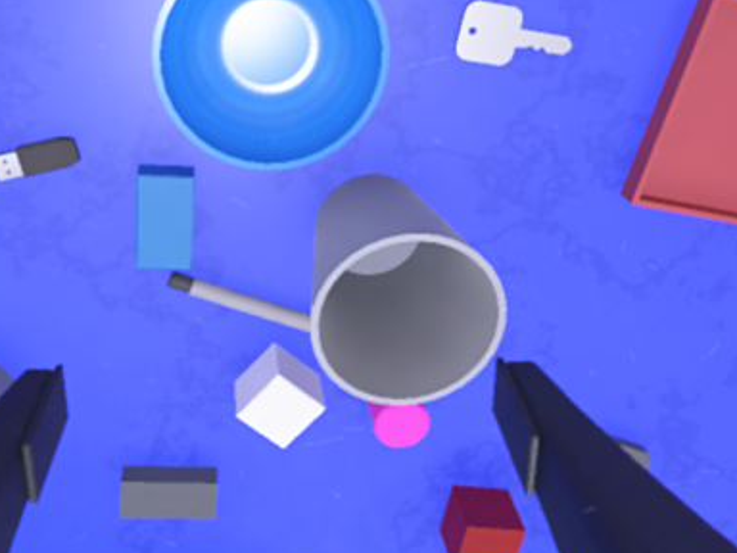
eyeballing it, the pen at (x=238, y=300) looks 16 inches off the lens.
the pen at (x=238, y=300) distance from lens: 18 inches.
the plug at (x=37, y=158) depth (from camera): 16 inches.
